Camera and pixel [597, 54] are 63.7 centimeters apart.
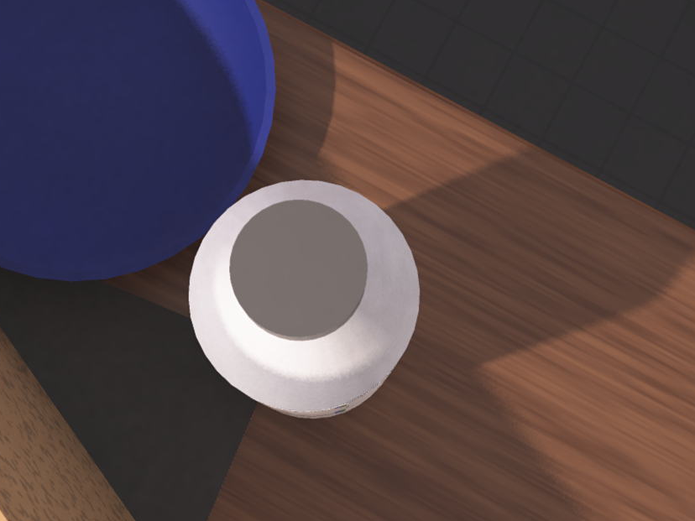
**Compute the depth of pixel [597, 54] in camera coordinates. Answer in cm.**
63.7 centimeters

